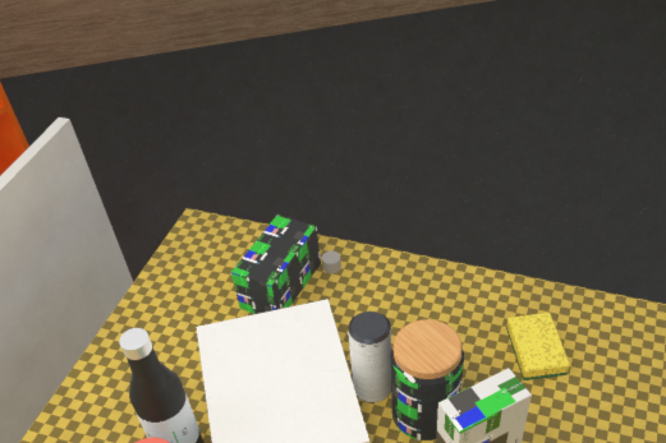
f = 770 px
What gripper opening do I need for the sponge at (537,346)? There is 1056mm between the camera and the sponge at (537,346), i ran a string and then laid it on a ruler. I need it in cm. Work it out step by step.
Depth = 105.6 cm (as stated)
Opposite edges: (515, 353), (559, 339)
Size in the image = √((559 − 515)² + (353 − 339)²) = 46 px
Real size = depth × size in the image / focal length = 105.6 × 46 / 770 = 6.3 cm
